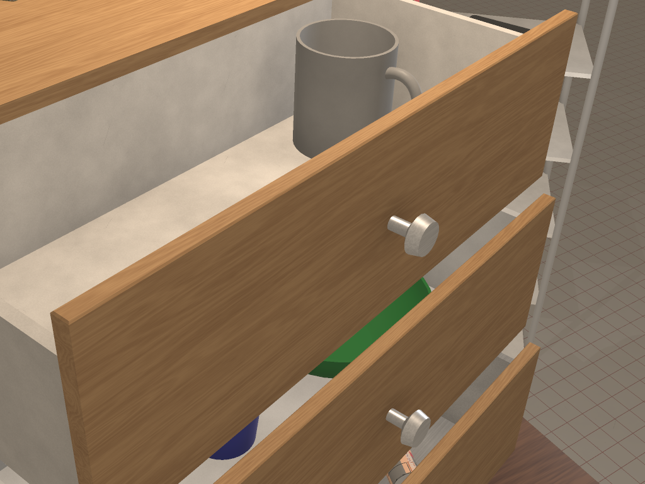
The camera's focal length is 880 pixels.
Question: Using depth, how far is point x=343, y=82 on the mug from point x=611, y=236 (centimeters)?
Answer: 232.8

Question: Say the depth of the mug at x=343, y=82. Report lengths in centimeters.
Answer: 72

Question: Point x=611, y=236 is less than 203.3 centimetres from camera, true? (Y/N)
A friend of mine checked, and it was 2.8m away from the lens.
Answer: N.

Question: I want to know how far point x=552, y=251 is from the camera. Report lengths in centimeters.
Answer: 206.4

